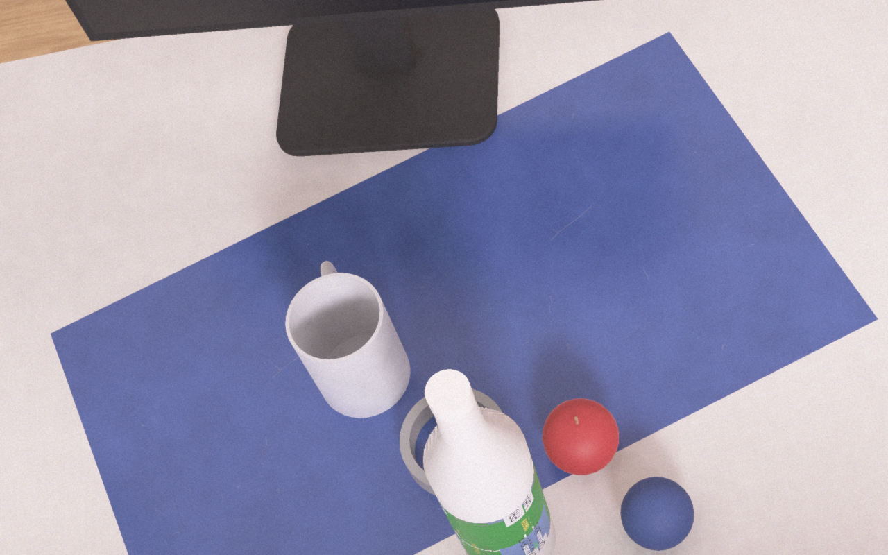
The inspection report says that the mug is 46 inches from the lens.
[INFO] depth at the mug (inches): 46
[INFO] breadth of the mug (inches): 2.8
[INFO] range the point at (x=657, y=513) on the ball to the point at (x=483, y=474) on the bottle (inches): 6.9
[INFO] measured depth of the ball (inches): 40.1
